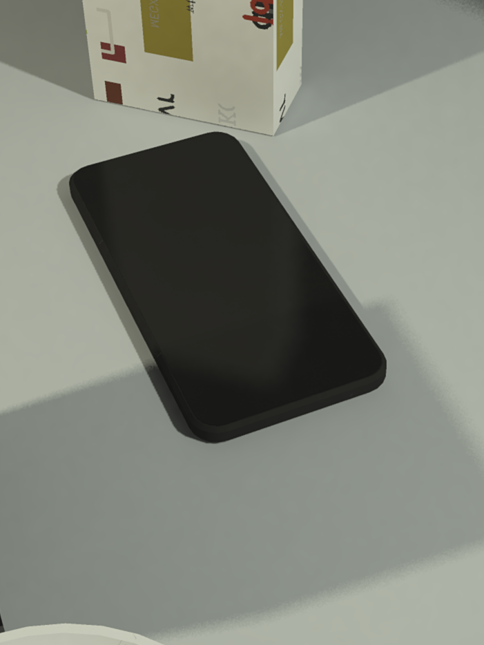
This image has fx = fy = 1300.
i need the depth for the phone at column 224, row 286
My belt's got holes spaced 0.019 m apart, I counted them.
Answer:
0.488 m
